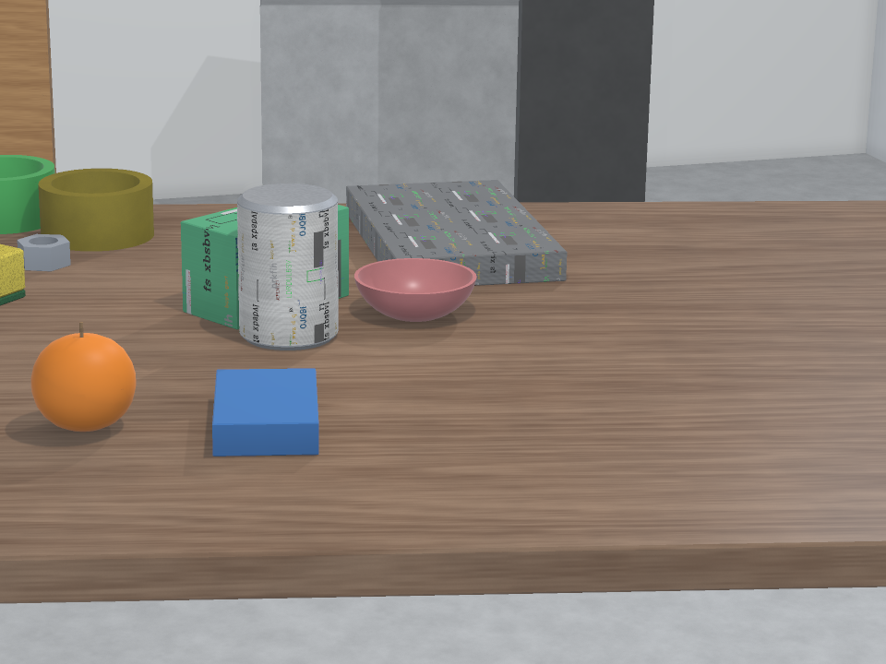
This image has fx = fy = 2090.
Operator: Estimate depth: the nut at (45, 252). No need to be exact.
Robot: 1.7 m
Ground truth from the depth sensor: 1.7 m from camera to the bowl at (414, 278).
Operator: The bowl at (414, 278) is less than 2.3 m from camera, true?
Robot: Yes
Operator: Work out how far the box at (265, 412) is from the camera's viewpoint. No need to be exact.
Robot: 1.4 m
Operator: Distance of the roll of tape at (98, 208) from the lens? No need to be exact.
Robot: 1.8 m
